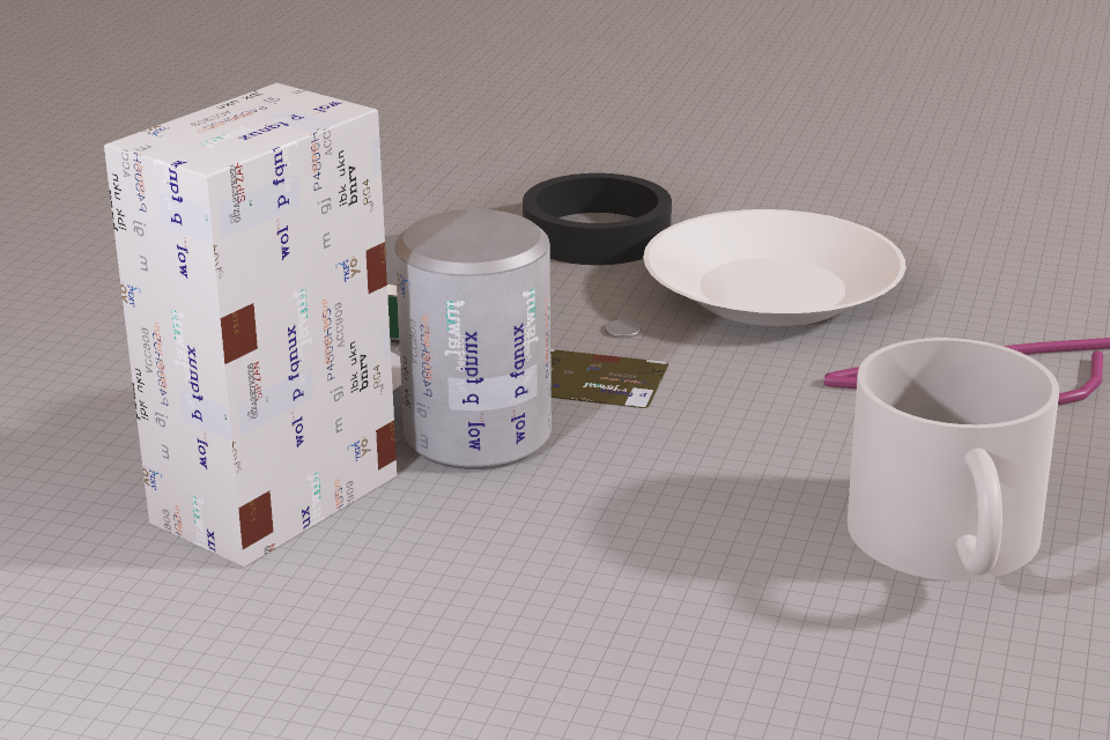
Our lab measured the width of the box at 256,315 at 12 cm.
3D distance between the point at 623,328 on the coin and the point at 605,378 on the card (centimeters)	6
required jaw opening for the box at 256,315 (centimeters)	12
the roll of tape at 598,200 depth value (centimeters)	124
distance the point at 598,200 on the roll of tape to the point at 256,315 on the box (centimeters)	45
